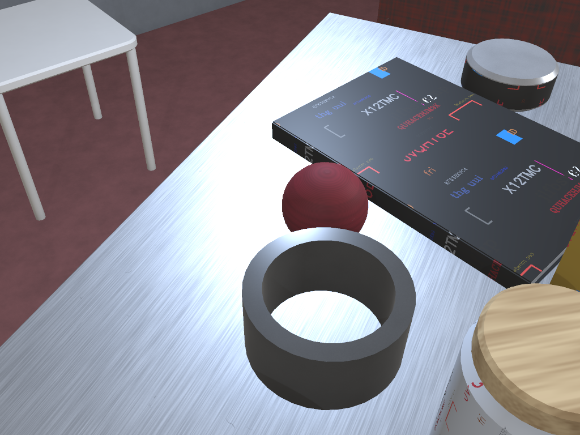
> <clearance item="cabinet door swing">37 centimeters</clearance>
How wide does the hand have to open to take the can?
8.3 centimeters
